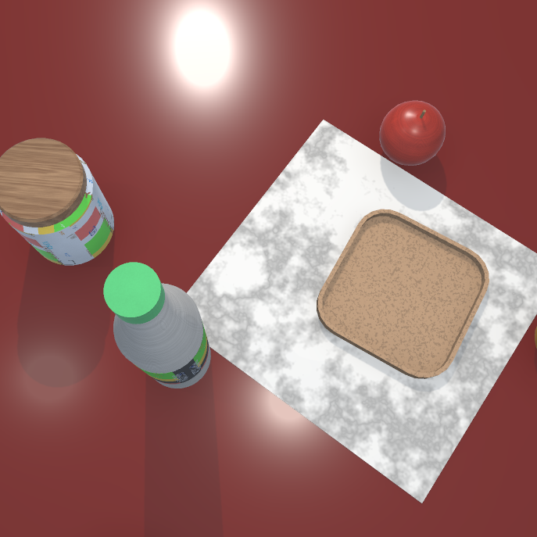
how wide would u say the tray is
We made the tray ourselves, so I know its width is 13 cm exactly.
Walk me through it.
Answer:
Real size = 13.0 cm (from the question)
So the width is 13.0 cm.
